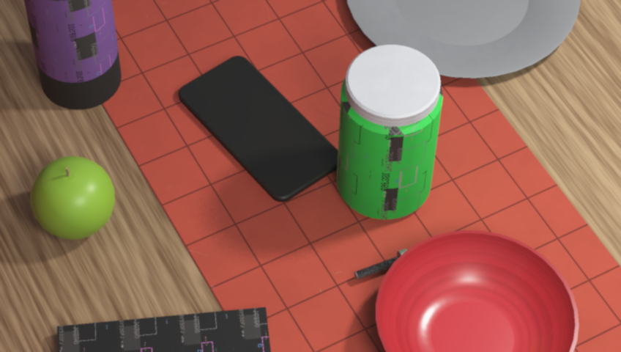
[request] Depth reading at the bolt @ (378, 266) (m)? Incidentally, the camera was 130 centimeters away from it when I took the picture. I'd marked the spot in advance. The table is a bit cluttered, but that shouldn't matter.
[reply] The camera is 1.3 metres from the bolt @ (378, 266).
